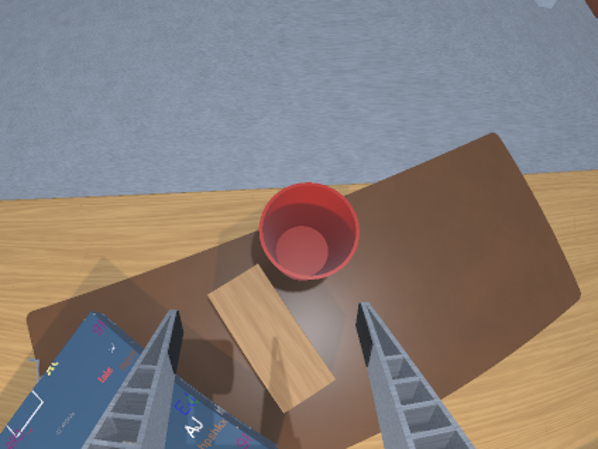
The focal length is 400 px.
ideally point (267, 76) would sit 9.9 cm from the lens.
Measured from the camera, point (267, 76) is 132.1 cm away.
